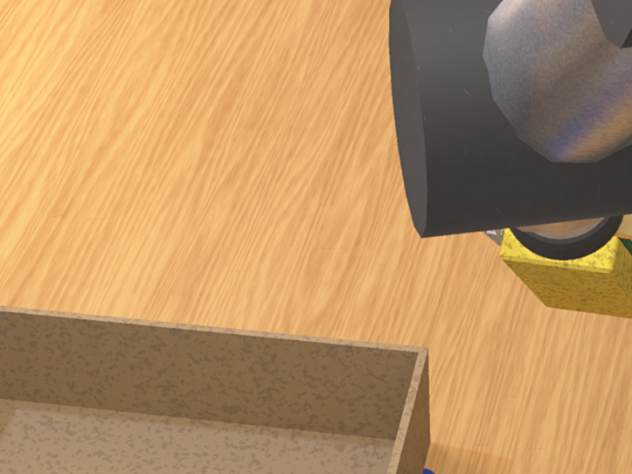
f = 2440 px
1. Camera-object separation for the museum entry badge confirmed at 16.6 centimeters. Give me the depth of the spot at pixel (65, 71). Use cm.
The spot at pixel (65, 71) sits about 180.6 centimeters away.
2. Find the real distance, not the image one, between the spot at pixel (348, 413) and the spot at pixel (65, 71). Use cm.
Approximately 45.8 centimeters.
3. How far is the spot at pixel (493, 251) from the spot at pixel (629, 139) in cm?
Around 61.7 centimeters, point to point.
